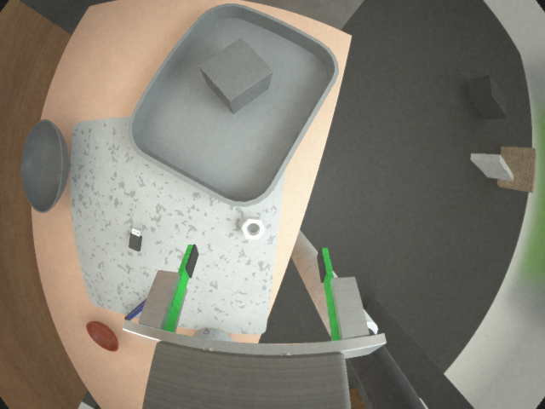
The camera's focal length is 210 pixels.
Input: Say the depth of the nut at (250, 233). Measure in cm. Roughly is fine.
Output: 26
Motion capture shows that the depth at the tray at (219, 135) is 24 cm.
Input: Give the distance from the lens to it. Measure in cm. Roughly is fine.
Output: 24
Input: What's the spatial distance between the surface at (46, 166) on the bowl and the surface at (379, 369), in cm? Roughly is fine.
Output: 64
